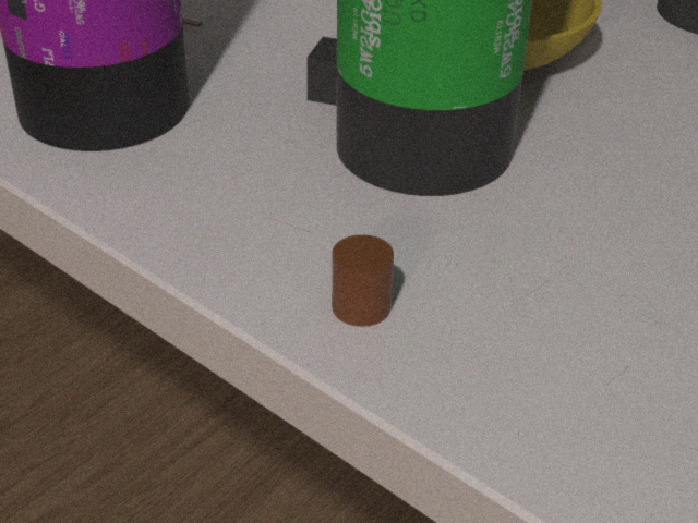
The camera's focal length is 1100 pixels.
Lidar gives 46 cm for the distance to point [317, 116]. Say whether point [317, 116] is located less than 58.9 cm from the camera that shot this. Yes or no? yes
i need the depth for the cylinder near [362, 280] 34.4 cm
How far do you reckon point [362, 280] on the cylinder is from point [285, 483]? 91 cm
